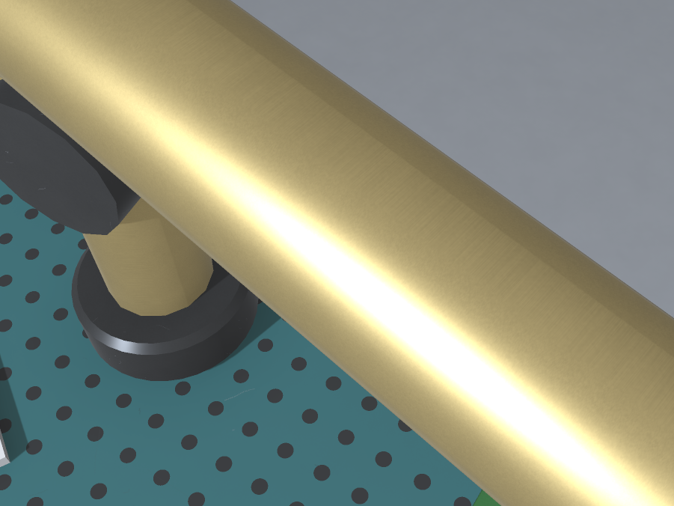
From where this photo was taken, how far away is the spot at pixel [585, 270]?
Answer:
about 185 mm
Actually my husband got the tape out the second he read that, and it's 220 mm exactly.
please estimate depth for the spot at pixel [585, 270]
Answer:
220 mm
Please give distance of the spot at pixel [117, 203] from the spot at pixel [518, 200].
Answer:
about 1363 mm
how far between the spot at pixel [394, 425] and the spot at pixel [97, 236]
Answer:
about 200 mm
